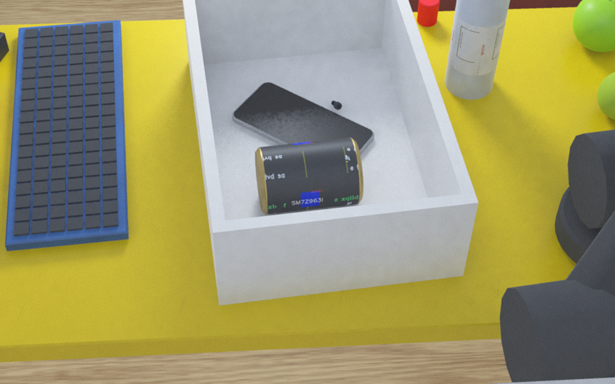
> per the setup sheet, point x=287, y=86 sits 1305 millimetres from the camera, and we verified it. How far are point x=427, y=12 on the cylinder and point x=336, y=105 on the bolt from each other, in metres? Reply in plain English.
I get 0.207m.
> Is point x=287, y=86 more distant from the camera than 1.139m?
Yes.
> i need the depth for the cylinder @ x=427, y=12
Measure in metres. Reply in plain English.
1.368m from the camera.
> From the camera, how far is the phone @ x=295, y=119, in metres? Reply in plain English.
The camera is 1.256m from the phone @ x=295, y=119.
